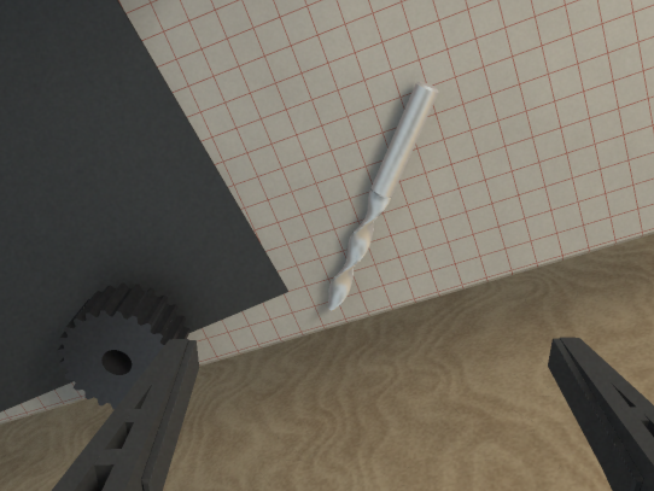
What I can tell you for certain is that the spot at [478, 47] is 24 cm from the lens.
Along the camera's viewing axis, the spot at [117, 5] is 24 cm out.
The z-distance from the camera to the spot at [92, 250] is 28 cm.
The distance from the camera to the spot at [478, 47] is 24 cm.
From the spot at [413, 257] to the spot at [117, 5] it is 16 cm.
